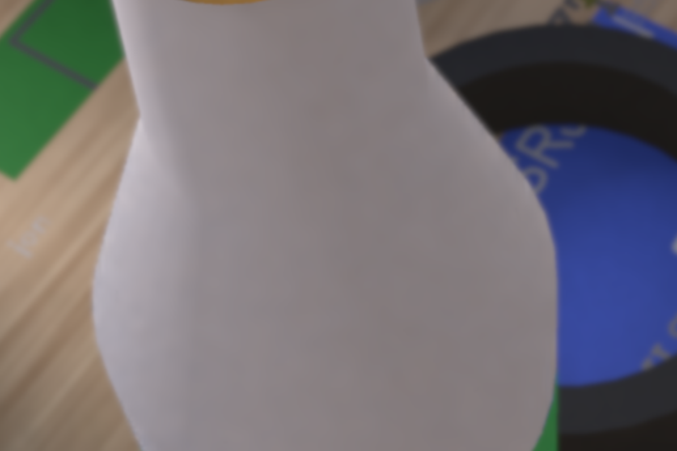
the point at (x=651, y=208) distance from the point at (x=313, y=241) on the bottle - 213 mm
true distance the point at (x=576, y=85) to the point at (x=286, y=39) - 234 mm
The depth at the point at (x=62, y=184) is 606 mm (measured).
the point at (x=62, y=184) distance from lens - 606 mm
